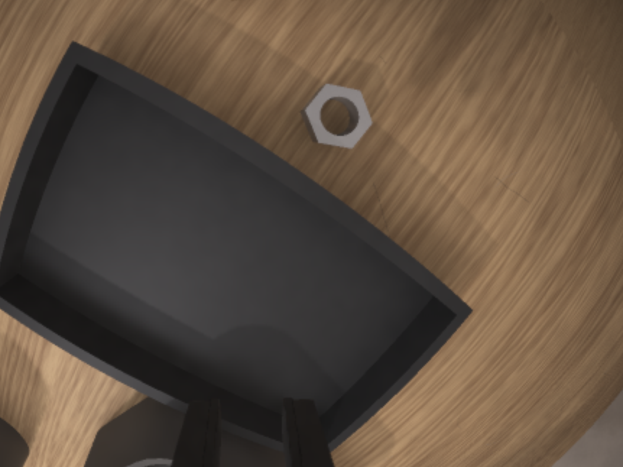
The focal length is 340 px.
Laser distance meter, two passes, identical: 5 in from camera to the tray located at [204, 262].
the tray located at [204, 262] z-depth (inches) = 5
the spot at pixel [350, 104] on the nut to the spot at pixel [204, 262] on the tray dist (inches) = 3
